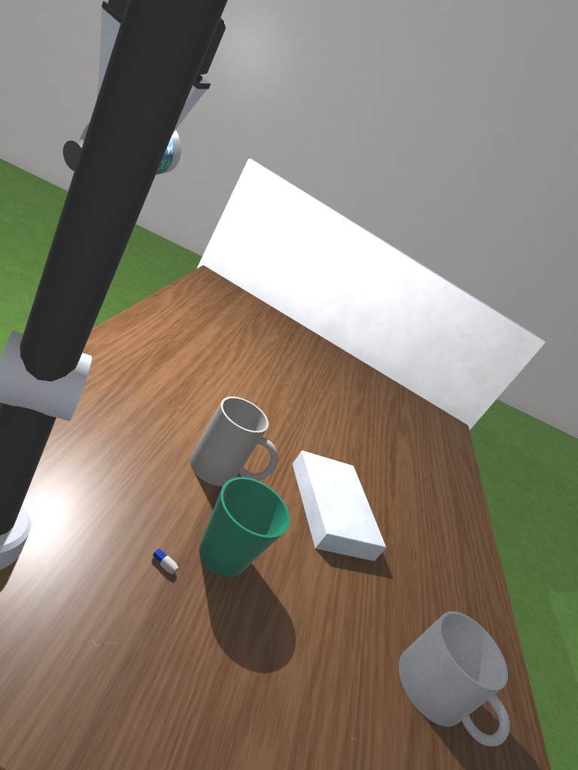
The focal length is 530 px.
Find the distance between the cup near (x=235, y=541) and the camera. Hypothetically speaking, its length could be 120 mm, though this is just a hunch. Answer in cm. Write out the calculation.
Physical span ≈ 10.8 cm
Edge pixels: (202, 559), (273, 489)
Span in the image = √((273 - 202)² + (559 - 489)²) = 100 px
Depth = focal length · physical span / span in the image = 530 · 10.8 / 100 = 57.2 cm
